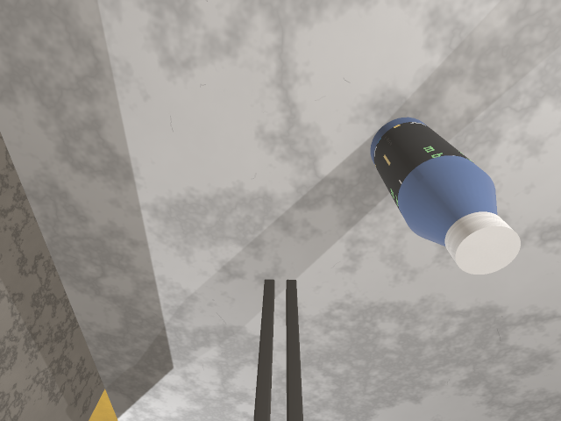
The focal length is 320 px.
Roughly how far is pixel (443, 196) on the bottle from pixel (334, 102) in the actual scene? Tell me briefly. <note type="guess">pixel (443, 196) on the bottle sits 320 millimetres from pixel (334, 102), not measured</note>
Looks like 131 millimetres.
